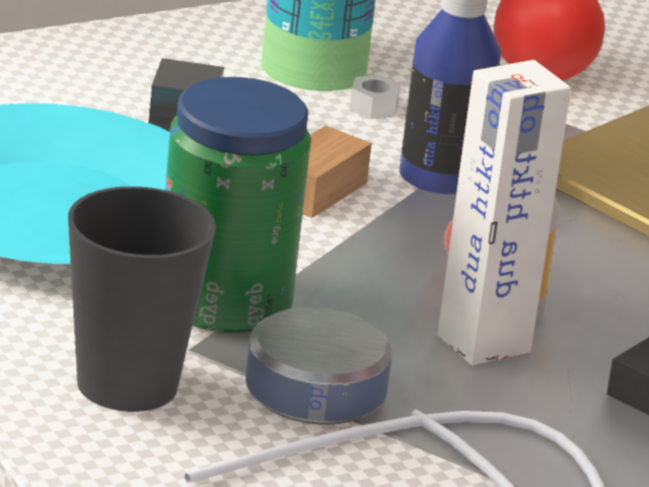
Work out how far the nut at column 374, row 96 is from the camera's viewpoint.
2.35 m
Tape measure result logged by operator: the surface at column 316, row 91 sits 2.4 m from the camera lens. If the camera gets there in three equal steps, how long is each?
0.8 m
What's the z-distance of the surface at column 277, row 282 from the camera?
2.08 m
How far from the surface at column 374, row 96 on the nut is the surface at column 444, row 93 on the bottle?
0.13 m
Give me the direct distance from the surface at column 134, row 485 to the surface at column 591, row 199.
0.48 m
